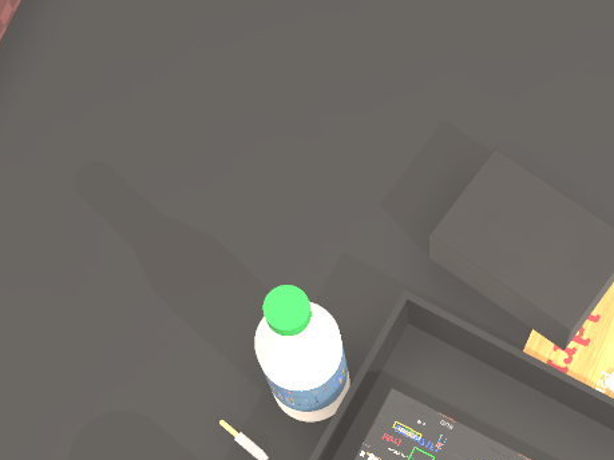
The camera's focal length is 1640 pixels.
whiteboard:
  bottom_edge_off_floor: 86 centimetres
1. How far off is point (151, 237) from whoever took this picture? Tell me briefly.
It's roughly 131.9 centimetres from the lens.
